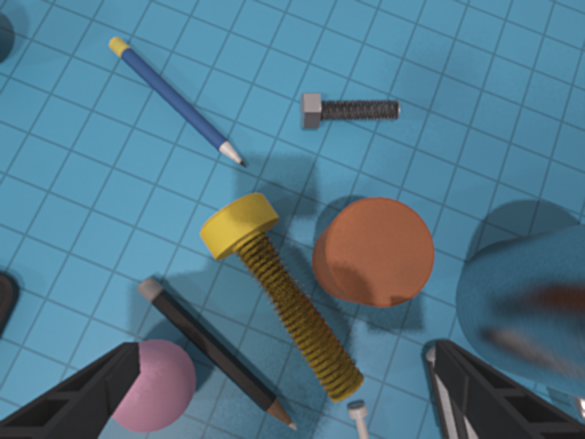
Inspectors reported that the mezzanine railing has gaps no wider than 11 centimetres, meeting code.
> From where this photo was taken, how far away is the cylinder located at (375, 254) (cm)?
~15.6 cm
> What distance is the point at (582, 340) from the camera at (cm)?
~12.7 cm
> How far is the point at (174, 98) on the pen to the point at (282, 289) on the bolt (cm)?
~12.3 cm
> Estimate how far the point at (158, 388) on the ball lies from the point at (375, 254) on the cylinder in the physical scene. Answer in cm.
~10.7 cm
